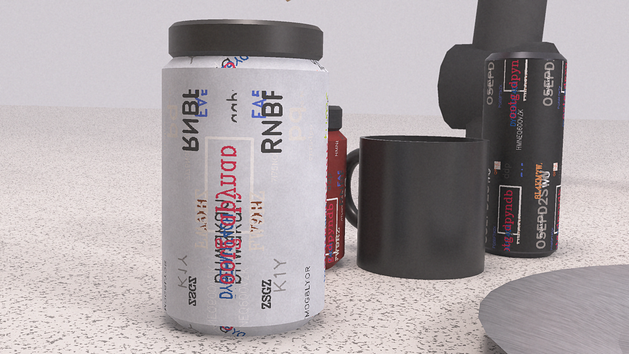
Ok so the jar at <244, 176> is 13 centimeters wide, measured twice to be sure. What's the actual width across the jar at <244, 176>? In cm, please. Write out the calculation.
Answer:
Real size ≈ 13.0 cm, as given
So the width is 13.0 cm.
